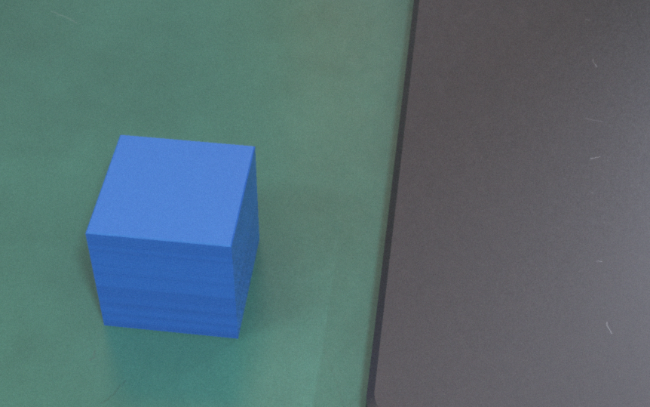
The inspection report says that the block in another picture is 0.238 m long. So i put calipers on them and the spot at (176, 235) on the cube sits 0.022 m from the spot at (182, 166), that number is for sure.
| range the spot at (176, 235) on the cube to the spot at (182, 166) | 0.022 m |
